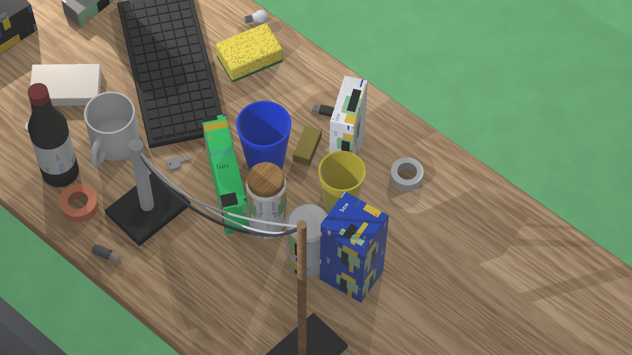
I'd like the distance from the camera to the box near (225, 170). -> around 2.24 m
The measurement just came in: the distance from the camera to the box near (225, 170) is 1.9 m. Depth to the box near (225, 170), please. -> 1.9 m
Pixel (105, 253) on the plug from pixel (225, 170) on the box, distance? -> around 0.19 m
